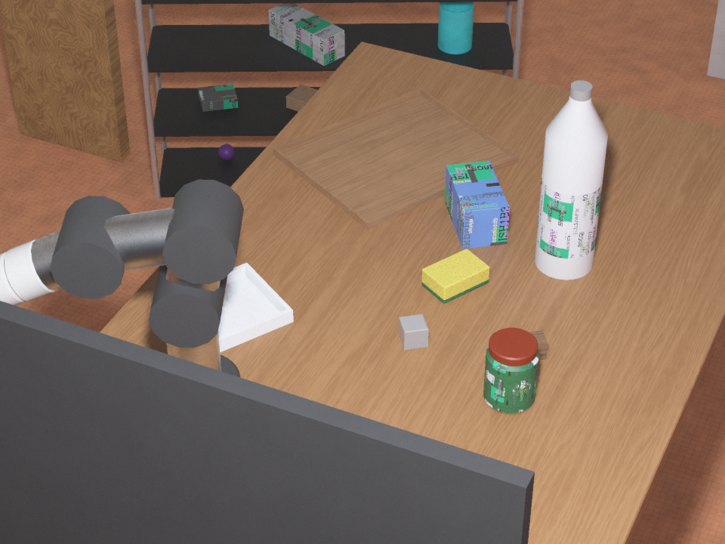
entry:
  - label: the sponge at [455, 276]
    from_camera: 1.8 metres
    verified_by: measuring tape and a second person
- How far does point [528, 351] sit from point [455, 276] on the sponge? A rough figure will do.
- It comes to 0.2 metres.
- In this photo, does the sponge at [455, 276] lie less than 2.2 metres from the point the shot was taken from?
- Yes.
